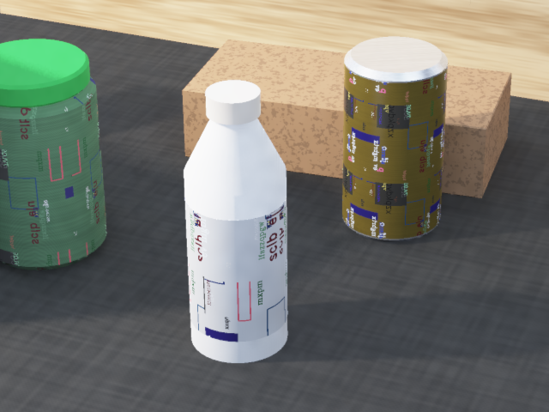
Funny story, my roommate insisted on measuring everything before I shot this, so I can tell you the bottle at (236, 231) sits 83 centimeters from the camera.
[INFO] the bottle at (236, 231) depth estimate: 83 centimeters
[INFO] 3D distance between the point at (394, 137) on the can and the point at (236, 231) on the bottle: 16.3 centimeters
